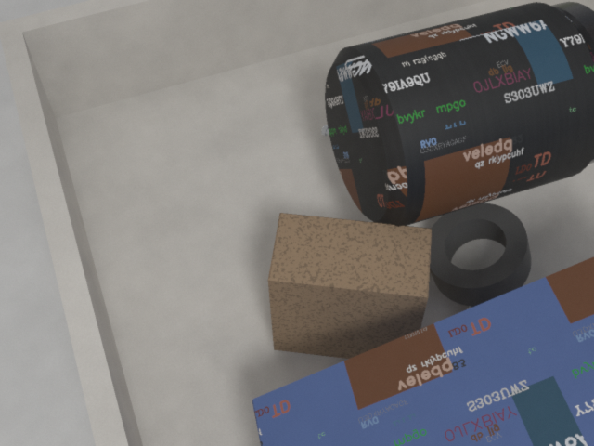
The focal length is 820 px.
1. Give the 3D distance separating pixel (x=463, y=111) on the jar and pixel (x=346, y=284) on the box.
91 millimetres.
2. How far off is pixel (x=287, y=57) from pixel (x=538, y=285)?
281 millimetres.
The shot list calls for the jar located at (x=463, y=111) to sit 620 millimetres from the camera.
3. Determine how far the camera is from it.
353 millimetres.
